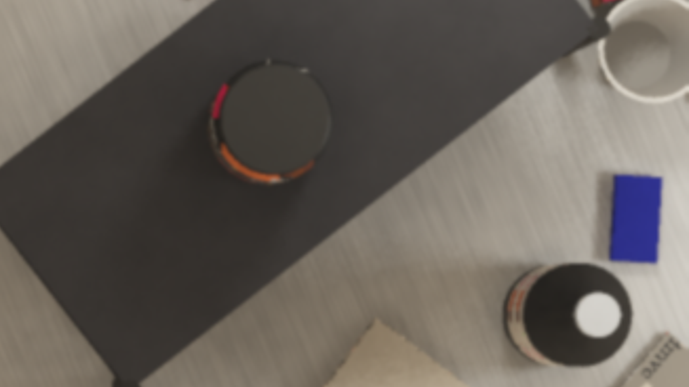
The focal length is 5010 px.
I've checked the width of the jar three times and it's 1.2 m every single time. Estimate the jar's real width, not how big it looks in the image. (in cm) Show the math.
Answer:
1.2 m can't be right, so I'll go by the picture.
Depth ~ 343.2 cm
Endpoints: (209, 121), (331, 121)
Size in the image = 331 - 209 = 122 px
Real size = depth * size in the image / focal length = 343.2 * 122 / 5010 = 8.4 cm
